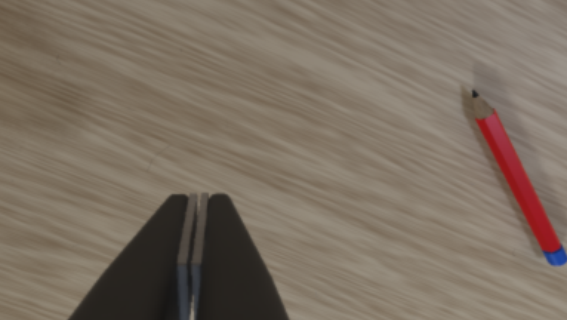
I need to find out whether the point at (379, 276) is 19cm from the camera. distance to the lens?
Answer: 24cm.
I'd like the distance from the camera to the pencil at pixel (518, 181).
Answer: 22cm.
